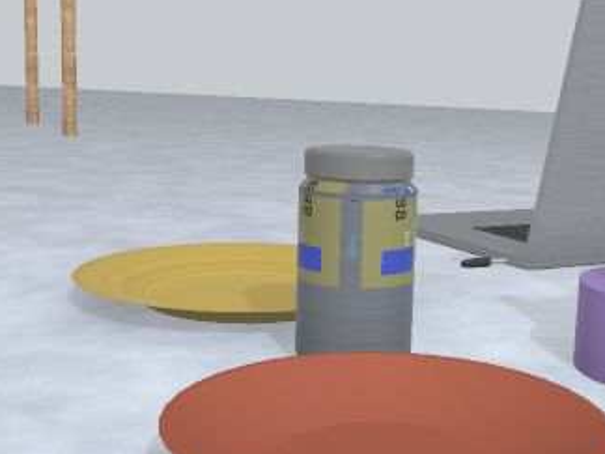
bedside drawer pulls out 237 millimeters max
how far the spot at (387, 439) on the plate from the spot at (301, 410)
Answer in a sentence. In the real scene, the spot at (387, 439) on the plate and the spot at (301, 410) are separated by 42 millimeters, point to point.
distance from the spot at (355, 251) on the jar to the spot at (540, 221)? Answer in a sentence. Measured point to point, the spot at (355, 251) on the jar and the spot at (540, 221) are 325 millimeters apart.
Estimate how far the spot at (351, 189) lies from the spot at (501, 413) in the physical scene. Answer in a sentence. In the real scene, the spot at (501, 413) and the spot at (351, 189) are separated by 137 millimeters, point to point.
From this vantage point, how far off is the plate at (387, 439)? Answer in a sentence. Seen from the camera, the plate at (387, 439) lies at a depth of 404 millimeters.
